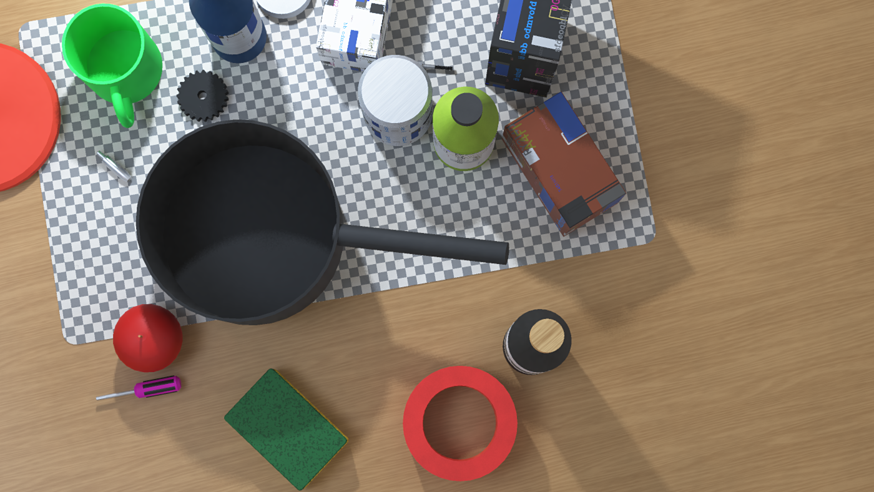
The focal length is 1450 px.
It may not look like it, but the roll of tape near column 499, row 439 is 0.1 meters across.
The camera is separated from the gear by 1.3 meters.
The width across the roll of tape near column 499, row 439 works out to 0.1 meters.
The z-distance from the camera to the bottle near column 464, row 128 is 1.2 meters.
